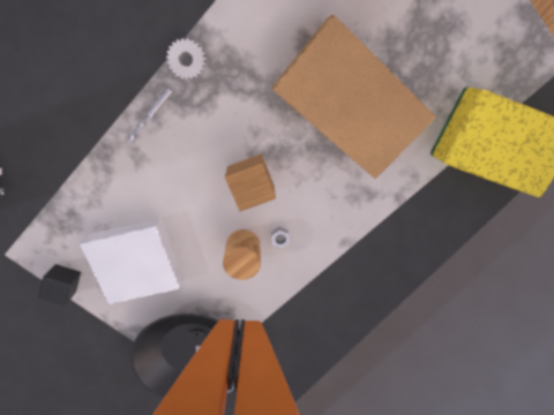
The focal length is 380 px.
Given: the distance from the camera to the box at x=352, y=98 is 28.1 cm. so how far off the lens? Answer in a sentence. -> Measured from the camera, the box at x=352, y=98 is 28.1 cm away.
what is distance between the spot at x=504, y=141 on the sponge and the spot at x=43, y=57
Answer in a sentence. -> The Euclidean distance from the spot at x=504, y=141 on the sponge to the spot at x=43, y=57 measures 35.7 cm.
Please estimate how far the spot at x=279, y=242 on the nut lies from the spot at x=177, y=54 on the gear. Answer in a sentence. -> The straight-line distance between the spot at x=279, y=242 on the nut and the spot at x=177, y=54 on the gear is 17.7 cm.
